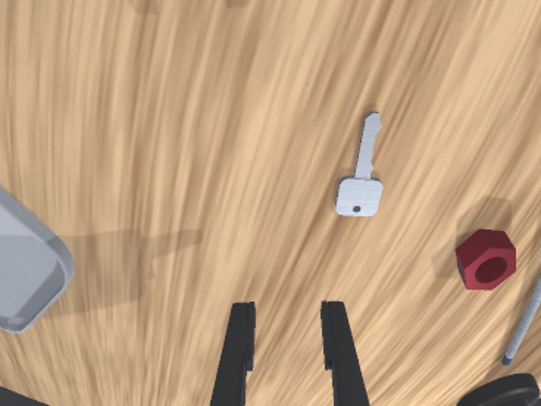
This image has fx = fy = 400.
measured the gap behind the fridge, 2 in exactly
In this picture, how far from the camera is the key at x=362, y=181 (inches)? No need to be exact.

7

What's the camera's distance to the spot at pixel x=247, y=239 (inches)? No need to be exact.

8

